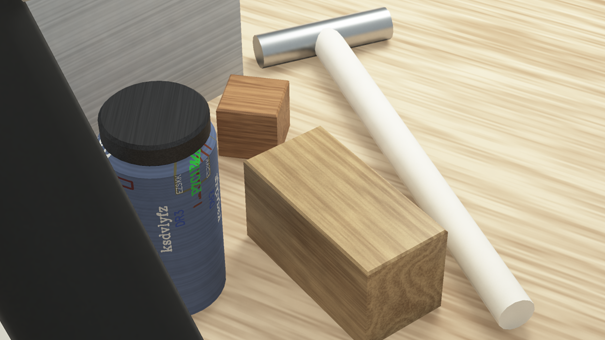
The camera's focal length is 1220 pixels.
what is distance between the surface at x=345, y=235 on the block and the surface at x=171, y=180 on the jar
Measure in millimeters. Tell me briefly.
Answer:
About 111 mm, straight-line.
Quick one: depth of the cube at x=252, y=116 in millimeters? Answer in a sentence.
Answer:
I'd say 851 mm.
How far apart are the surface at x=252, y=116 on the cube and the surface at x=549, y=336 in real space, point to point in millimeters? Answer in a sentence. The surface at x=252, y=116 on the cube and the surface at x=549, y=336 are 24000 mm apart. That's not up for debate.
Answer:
It looks closer to 255 mm, so I'd double-check that 24000 mm.
